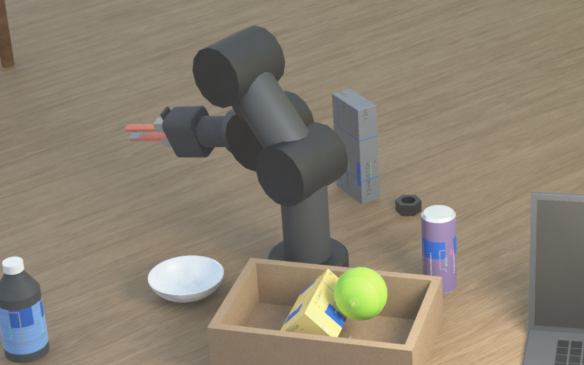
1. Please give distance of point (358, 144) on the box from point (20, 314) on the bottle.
0.67 metres
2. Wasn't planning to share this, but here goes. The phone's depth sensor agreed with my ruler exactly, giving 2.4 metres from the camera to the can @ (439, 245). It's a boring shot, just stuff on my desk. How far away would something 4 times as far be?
9.6 metres
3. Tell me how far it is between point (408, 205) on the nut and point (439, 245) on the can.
0.28 metres
